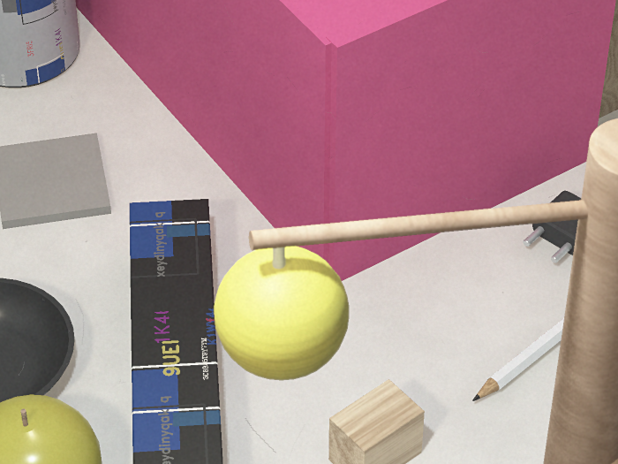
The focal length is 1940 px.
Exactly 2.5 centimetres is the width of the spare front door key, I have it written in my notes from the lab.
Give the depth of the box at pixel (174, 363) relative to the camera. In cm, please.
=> Depth: 98.2 centimetres.
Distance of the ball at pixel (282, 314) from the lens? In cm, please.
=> The camera is 55.2 centimetres from the ball at pixel (282, 314).
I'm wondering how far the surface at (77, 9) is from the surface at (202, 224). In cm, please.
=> Roughly 24.7 centimetres in a straight line.
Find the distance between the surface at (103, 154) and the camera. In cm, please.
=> About 114.2 centimetres from the camera.
